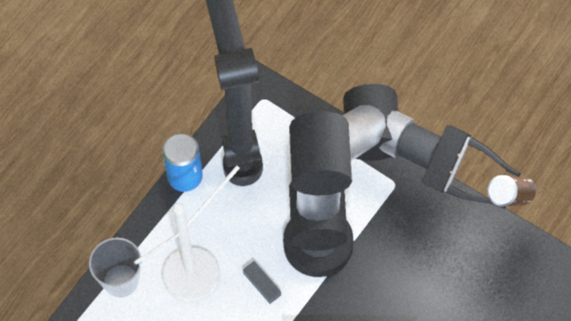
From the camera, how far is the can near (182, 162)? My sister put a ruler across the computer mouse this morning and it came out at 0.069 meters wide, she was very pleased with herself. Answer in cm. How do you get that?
Actual size ≈ 6.3 cm
Opposite edges: (165, 165), (199, 159)
Size in pixels = √((199 - 165)² + (165 - 159)²) = 35 px
Focal length ≈ 1730 px
Distance = focal length · actual size / size in pixels = 1730 · 6.3 / 35 = 311.4 cm
